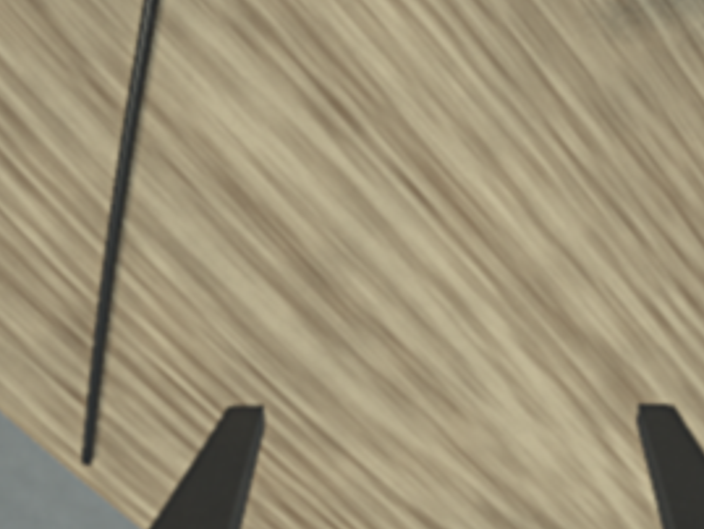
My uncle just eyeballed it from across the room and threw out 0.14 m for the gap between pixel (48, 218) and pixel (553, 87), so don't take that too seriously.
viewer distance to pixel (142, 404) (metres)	0.4
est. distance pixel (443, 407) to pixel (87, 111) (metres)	0.18
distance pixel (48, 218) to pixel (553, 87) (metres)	0.19
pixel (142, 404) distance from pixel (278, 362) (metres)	0.06
